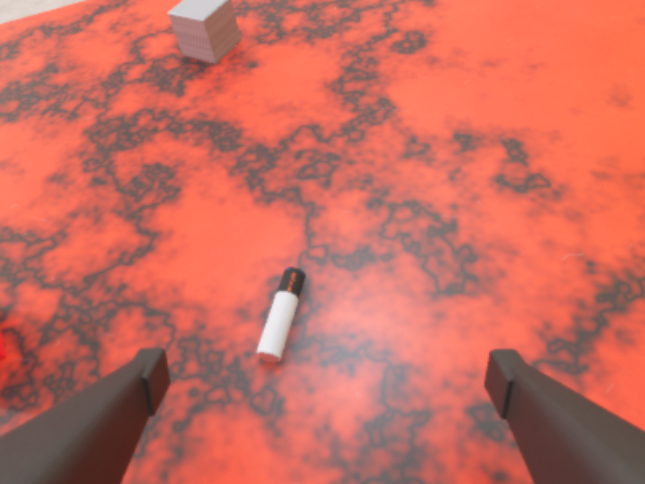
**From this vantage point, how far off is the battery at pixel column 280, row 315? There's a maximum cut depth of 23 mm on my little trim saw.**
Approx. 201 mm

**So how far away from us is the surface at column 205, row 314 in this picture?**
Approx. 217 mm

